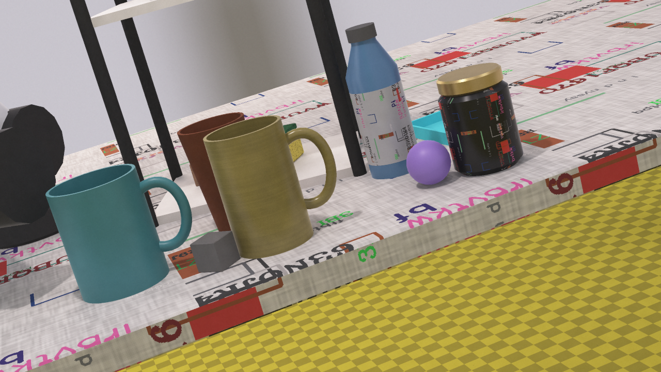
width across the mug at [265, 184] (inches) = 4.2
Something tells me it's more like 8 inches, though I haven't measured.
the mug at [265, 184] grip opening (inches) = 4.2
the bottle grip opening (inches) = 2.1
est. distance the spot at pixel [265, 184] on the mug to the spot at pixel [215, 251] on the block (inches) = 2.9
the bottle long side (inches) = 6.2
